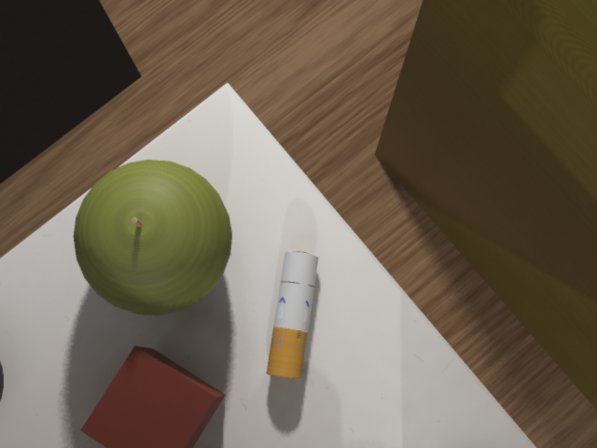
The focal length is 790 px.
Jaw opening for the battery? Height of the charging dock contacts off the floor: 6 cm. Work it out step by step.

Depth ≈ 41.2 cm
Opposite edges: (276, 311), (308, 316)
Apparent span = sqrt((308 - 276)^2 + (316 - 311)^2) = 32 px
True span = depth * apparent span / focal length = 41.2 * 32 / 790 = 1.7 cm
